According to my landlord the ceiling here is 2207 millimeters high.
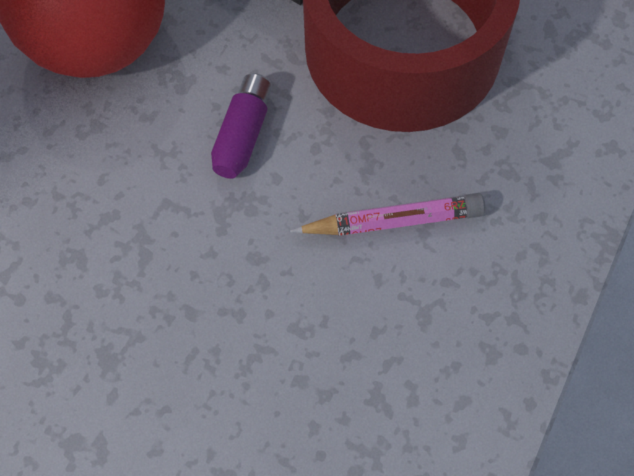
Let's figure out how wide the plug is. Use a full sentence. Width-wise, the plug comes in at 17 millimeters.
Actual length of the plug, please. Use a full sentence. The longest visible dimension of the plug is 52 millimeters.
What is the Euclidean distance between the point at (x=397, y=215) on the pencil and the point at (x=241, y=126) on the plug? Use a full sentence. The straight-line distance between the point at (x=397, y=215) on the pencil and the point at (x=241, y=126) on the plug is 81 millimeters.
